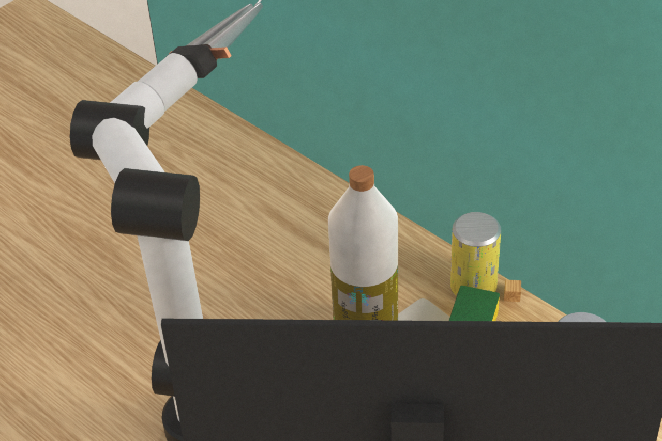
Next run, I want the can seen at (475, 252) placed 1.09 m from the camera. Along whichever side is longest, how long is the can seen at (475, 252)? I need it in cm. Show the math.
Distance from the camera ≈ 184.0 cm
Endpoints: (474, 287), (477, 212)
Apparent size = √((477 − 474)² + (287 − 212)²) = 75 px
Focal length ≈ 1340 px
Physical size = distance from the camera × apparent size ÷ focal length = 184.0 × 75 ÷ 1340 = 10.3 cm
